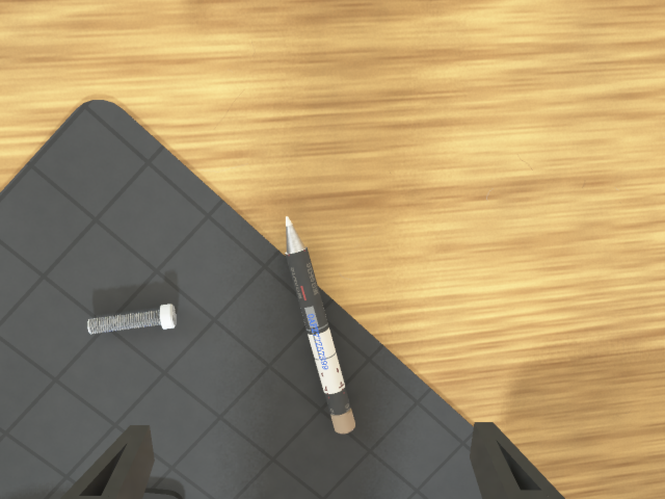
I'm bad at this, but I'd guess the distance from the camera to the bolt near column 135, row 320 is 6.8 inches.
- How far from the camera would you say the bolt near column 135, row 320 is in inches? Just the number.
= 8.3
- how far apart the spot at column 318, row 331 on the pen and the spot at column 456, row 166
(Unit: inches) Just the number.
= 3.4
